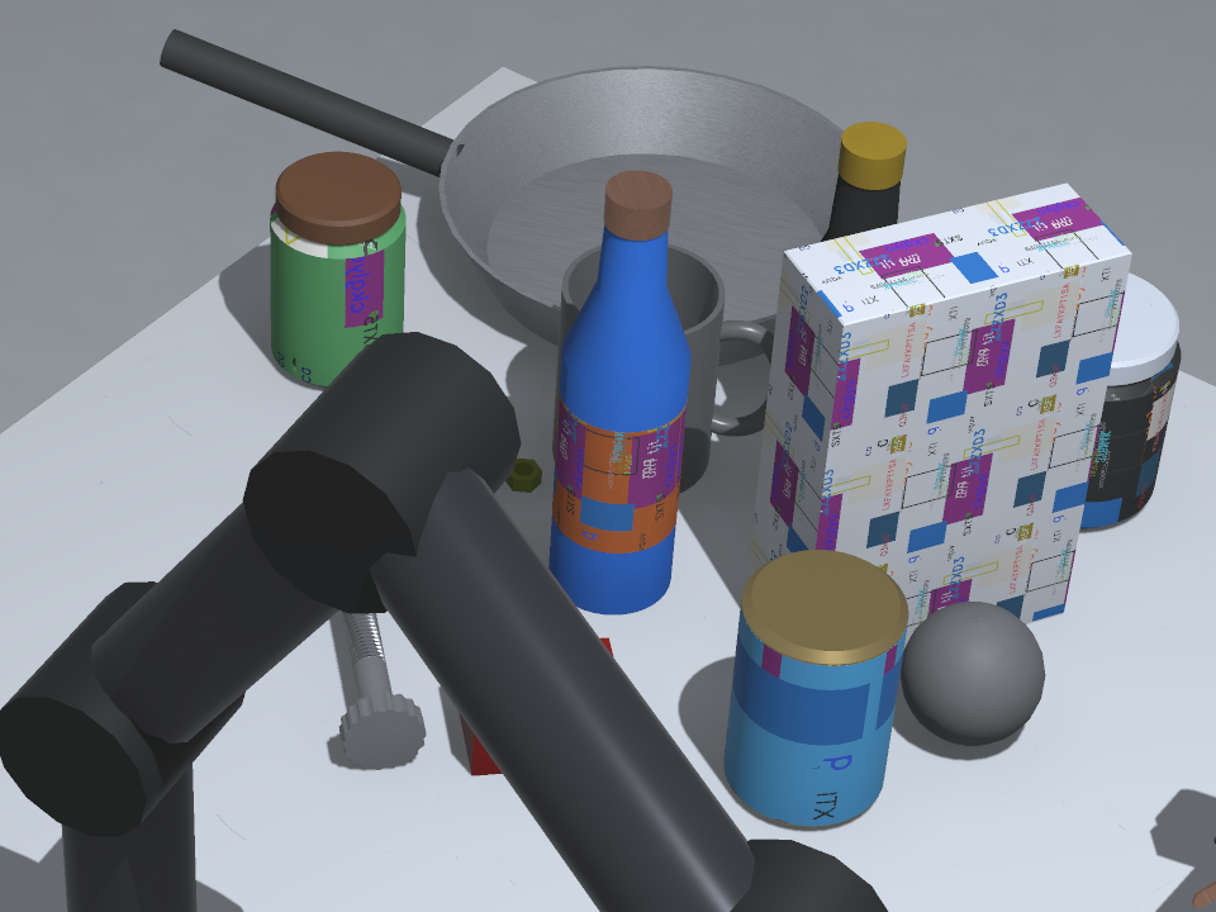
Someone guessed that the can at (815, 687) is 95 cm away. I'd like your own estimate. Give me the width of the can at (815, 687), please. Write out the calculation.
Distance from the camera ≈ 156.2 cm
Edges: (732, 678), (896, 698)
Apparent size = √((896 − 732)² + (698 − 678)²) = 165 px
Focal length ≈ 3520 px
Physical size = distance from the camera × apparent size / focal length = 156.2 × 165 / 3520 = 7.3 cm
